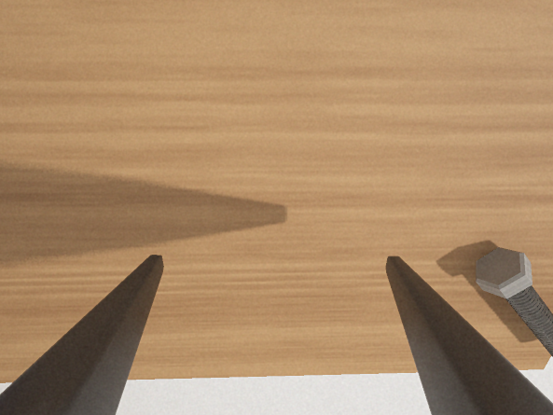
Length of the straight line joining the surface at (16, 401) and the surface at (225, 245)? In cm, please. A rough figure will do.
8 centimetres
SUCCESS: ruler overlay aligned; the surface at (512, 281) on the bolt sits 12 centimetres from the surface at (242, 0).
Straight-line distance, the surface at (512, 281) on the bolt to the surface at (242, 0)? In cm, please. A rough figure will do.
12 centimetres
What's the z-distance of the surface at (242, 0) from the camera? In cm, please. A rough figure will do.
9 centimetres
